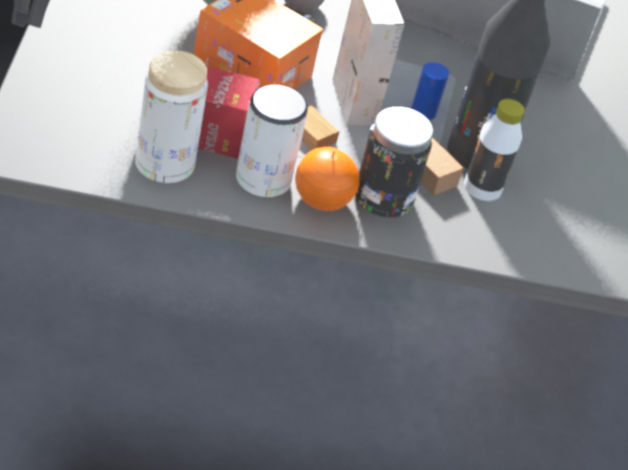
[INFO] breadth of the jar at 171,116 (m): 0.07
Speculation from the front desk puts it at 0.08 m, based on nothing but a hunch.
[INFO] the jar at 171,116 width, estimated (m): 0.07
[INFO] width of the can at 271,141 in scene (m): 0.06
